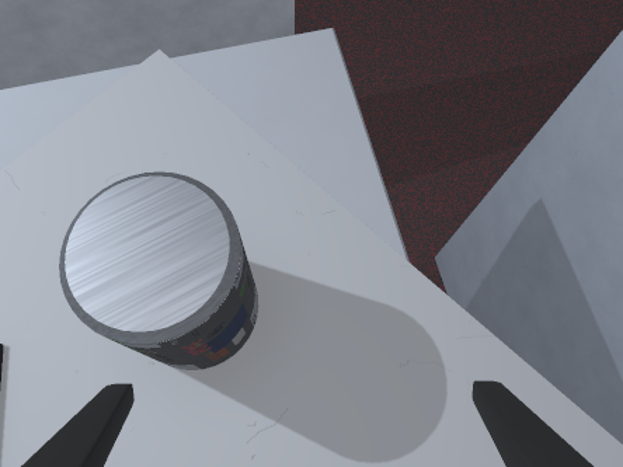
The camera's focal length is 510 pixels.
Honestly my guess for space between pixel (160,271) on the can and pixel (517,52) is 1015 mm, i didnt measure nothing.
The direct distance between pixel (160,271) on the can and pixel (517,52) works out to 1438 mm.
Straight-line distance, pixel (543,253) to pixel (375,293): 507 mm.
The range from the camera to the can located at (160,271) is 199 mm.
